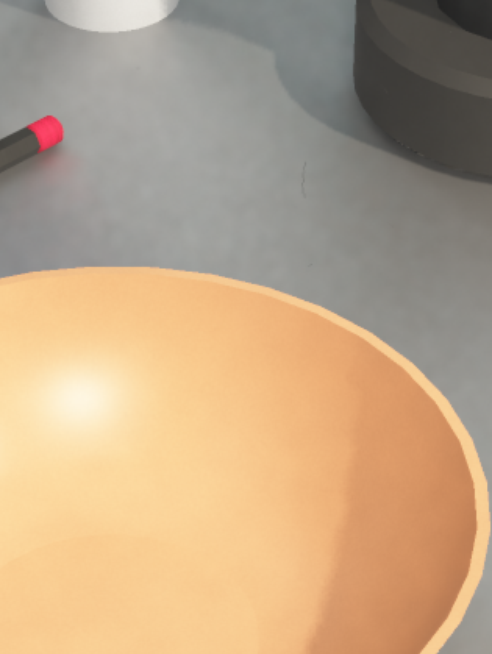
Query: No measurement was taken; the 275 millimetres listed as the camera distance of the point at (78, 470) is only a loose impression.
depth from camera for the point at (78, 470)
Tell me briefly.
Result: That's 619 millimetres.
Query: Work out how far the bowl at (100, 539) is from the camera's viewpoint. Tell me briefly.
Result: Roughly 607 millimetres.
